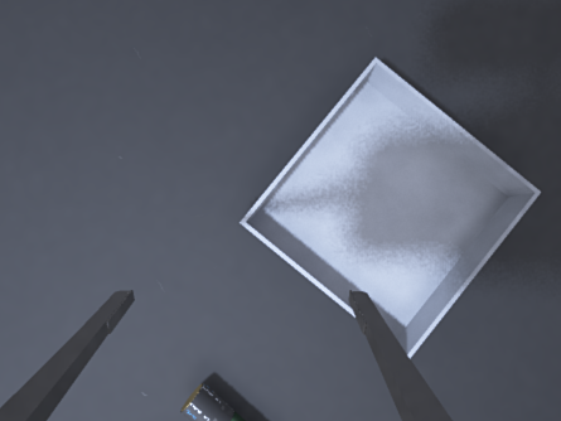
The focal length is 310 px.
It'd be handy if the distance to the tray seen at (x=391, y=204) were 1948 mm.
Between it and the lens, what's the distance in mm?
215 mm

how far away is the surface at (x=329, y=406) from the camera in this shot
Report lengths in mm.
203 mm

